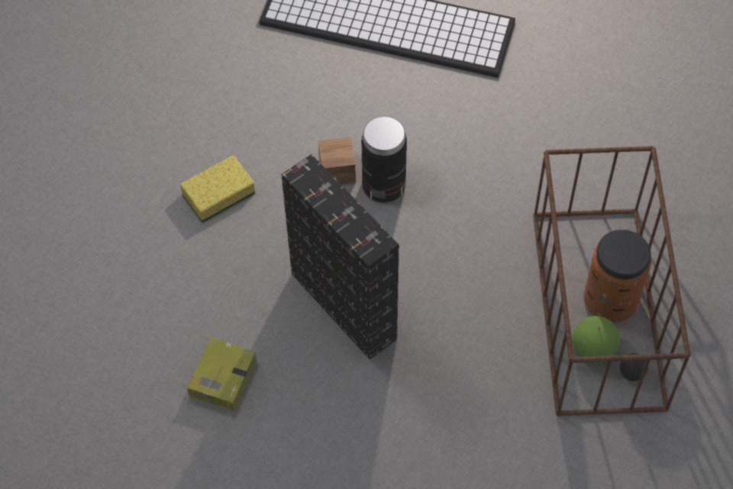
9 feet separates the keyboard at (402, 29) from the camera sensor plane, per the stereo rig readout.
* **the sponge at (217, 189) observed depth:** 8 feet.
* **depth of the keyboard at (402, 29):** 9 feet.
